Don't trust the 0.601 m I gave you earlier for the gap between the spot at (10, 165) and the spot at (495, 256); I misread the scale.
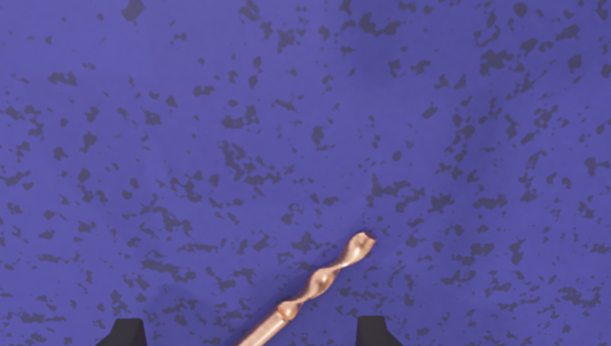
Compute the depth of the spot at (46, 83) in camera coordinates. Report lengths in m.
~0.125 m.

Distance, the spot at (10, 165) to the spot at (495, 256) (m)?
~0.148 m.

